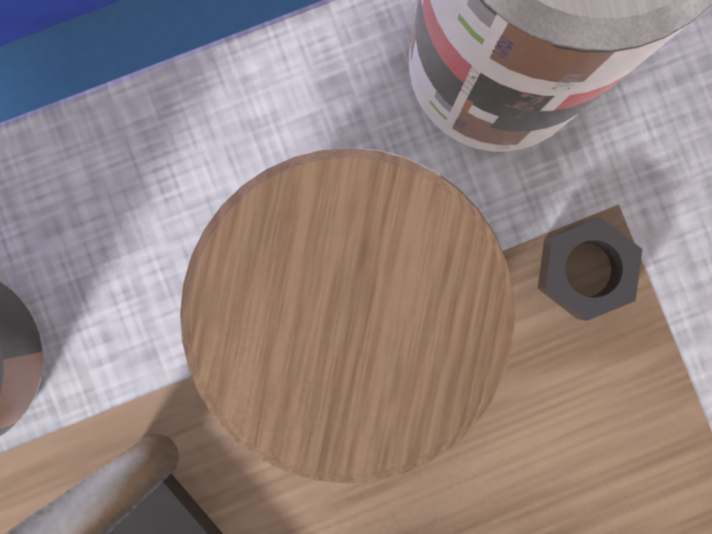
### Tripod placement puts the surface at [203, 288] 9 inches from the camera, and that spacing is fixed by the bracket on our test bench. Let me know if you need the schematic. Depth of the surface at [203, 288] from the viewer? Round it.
9 inches

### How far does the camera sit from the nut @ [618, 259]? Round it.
around 14 inches

